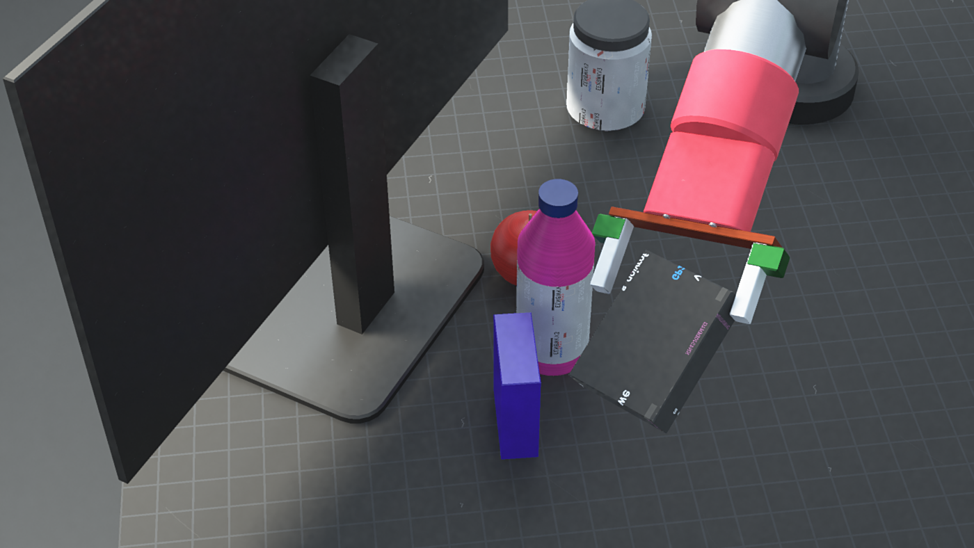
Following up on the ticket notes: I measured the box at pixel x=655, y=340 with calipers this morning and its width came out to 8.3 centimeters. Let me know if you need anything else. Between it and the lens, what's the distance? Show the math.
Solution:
Physical size ≈ 8.3 cm, as given
Opposite edges: (608, 309), (705, 368)
Size in the image = √((705 − 608)² + (368 − 309)²) = 114 px
Focal length ≈ 1570 px
Distance = focal length × physical size ÷ size in the image = 1570 × 8.3 ÷ 114 = 114.3 cm
